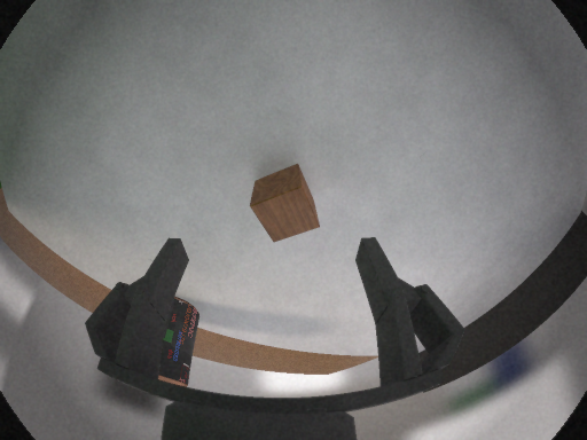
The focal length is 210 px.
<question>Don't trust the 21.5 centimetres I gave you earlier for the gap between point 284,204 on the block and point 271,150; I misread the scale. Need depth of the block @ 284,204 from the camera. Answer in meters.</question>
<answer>0.115</answer>
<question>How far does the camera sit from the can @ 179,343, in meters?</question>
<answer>0.189</answer>
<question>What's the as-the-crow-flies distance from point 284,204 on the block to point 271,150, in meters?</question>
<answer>0.038</answer>
